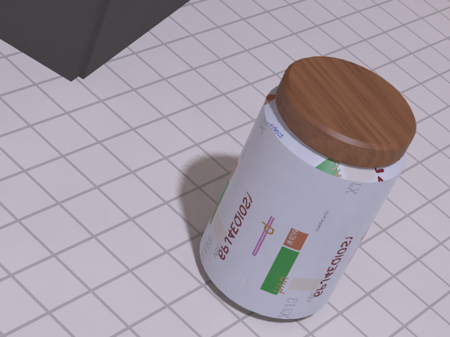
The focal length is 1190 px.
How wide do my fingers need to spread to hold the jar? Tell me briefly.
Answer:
Edge to edge, the jar spans 7.5 centimetres.
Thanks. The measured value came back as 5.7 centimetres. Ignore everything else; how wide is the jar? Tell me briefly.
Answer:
The width of the jar is 5.7 centimetres.
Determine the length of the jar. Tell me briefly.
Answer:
The span of the jar along its longest direction is 10.6 centimetres.
